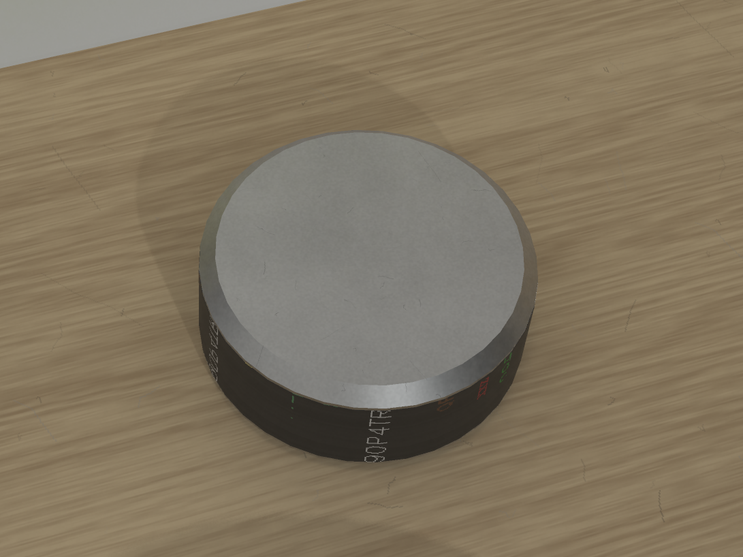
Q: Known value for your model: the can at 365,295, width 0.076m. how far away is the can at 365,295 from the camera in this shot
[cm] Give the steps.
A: Real size: about 7.6 cm (from the question)
Endpoints: (199, 296), (535, 296)
Size in the image = 535 - 199 = 336 px
Focal length: about 1930 px
Distance = focal length * real size / size in the image = 1930 * 7.6 / 336 = 43.7 cm
